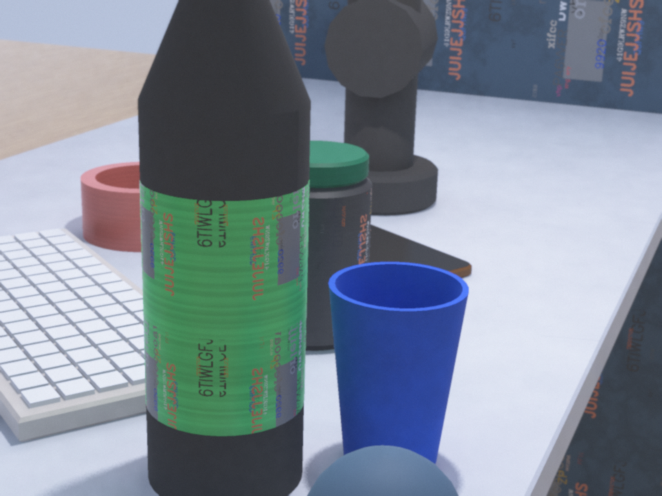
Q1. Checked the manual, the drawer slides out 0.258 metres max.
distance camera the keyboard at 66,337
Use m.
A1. 0.656

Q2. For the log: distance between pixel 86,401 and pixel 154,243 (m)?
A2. 0.141

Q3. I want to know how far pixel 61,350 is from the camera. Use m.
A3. 0.642

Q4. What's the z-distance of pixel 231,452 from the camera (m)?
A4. 0.499

